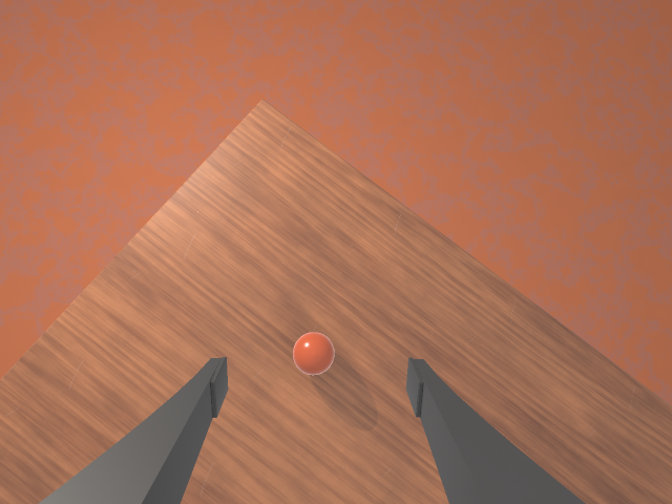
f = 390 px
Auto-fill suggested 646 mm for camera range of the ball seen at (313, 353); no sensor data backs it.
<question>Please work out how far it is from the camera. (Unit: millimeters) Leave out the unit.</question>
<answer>397</answer>
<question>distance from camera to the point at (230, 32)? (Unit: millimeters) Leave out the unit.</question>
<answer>1384</answer>
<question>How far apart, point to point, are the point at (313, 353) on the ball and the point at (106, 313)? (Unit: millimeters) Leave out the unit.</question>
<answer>235</answer>
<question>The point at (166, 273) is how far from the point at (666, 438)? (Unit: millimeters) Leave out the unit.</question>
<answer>626</answer>
